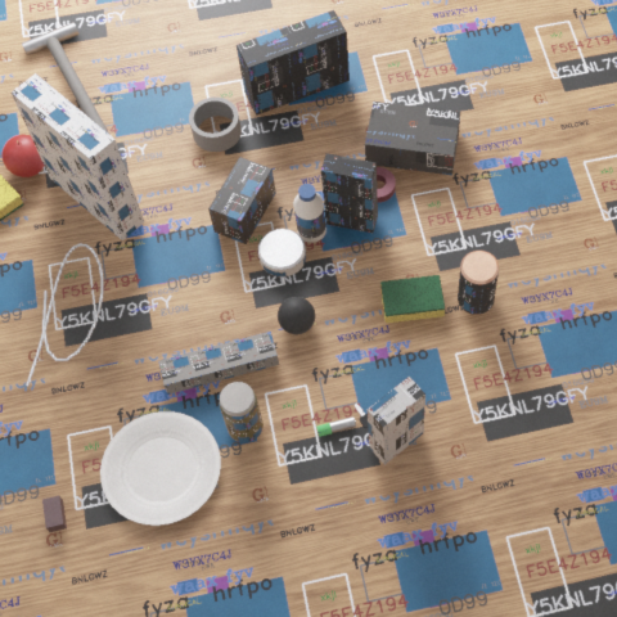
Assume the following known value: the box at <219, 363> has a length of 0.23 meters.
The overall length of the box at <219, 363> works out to 0.23 meters.
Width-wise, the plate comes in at 0.23 meters.
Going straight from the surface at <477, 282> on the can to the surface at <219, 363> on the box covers 0.54 meters.
